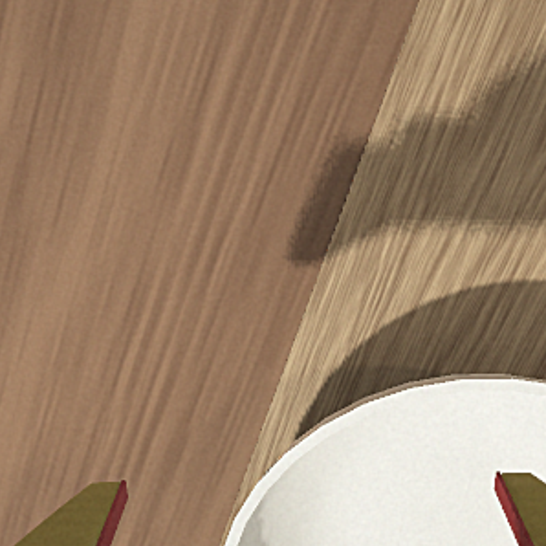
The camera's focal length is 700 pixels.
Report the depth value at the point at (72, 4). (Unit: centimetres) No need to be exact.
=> 17 centimetres
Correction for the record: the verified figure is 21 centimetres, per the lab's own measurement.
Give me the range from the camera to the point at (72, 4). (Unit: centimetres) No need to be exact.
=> 21 centimetres
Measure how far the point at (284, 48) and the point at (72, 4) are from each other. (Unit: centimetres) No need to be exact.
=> 6 centimetres
